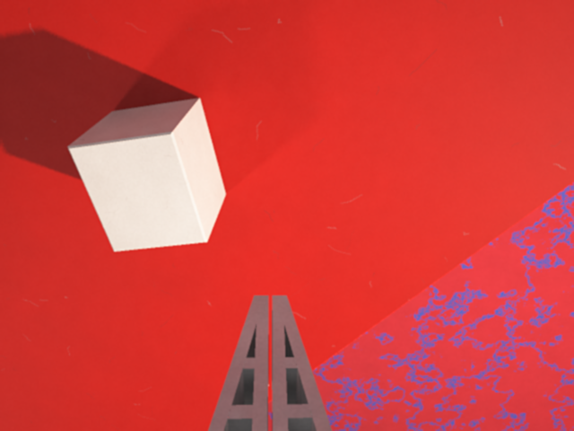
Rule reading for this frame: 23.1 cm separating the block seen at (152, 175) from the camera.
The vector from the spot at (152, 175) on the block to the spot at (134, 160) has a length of 1.1 cm.
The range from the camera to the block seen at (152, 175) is 23.1 cm.
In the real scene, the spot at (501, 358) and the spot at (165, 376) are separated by 196.8 cm, point to point.
